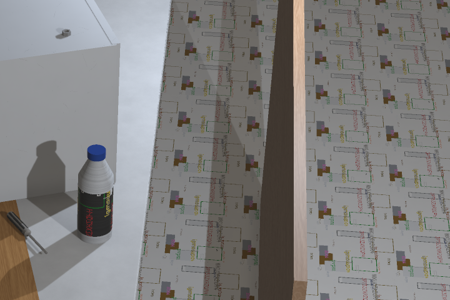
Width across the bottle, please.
0.2 feet

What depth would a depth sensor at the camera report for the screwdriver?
9.4 feet

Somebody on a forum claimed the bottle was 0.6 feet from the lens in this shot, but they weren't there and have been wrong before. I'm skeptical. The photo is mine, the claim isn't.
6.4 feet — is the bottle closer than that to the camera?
No

